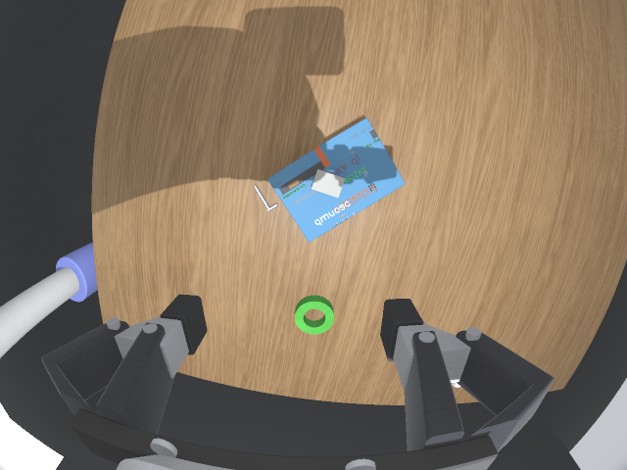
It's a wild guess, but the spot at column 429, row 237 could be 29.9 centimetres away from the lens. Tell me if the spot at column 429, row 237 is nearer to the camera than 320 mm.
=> Nope
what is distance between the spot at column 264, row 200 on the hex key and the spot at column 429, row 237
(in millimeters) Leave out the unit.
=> 237
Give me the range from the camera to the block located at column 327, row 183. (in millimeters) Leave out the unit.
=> 322
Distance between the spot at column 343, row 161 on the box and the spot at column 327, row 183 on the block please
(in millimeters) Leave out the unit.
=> 35
